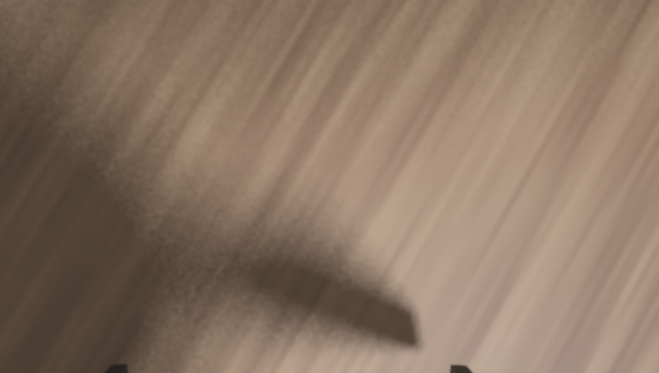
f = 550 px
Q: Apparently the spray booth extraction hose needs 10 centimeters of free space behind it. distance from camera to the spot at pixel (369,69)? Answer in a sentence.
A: It's 15.6 centimeters away.
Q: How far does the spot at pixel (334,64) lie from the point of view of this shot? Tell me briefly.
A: Approximately 15.4 centimeters.
